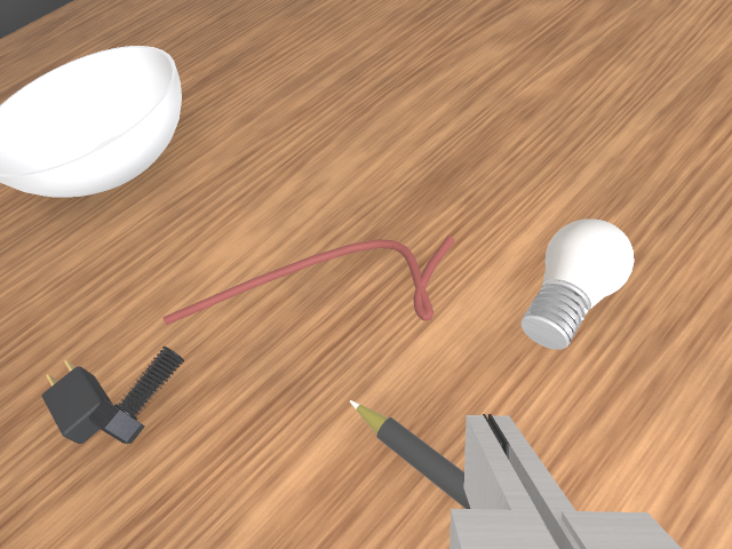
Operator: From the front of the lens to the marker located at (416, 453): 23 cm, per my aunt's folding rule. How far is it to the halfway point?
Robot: Going by the figure you gave, it's 11.5 cm.
